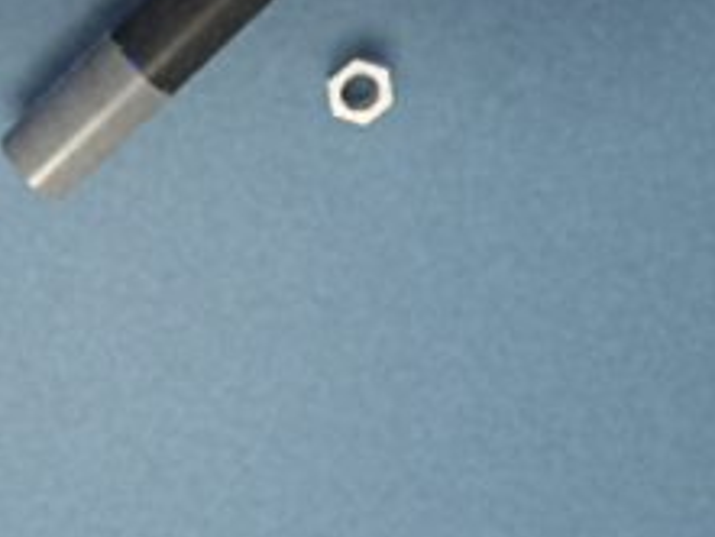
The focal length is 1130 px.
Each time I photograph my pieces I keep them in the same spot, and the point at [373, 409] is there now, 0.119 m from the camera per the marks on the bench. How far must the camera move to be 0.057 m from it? 0.062 m.
